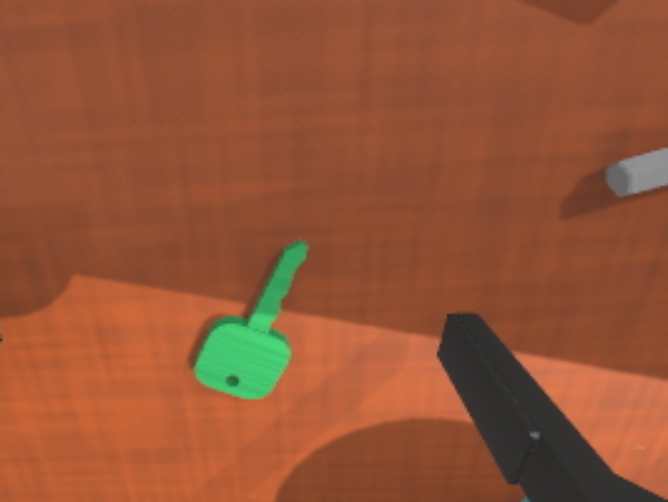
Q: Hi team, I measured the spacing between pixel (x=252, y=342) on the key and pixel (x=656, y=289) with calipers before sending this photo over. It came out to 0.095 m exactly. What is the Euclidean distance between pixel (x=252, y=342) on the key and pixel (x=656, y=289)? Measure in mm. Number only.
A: 95
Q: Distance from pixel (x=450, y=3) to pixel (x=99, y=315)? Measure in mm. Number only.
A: 99
